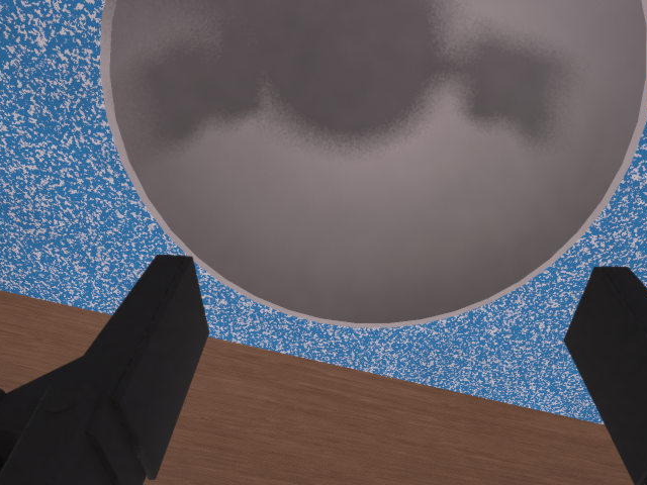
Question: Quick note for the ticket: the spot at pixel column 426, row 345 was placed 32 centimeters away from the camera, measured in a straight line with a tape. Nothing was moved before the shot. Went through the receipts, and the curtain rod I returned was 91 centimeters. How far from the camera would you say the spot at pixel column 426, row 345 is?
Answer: 32 centimeters

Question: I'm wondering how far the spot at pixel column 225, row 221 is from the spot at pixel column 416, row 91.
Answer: 10.9 centimeters

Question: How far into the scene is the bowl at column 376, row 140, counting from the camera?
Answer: 23.1 centimeters

